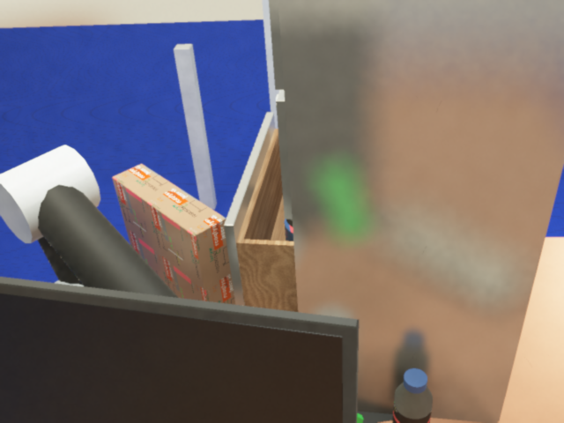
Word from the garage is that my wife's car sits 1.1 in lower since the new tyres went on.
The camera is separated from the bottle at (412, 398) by 30.1 in.
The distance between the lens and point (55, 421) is 19.5 in.
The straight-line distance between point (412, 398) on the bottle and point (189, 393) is 16.8 in.
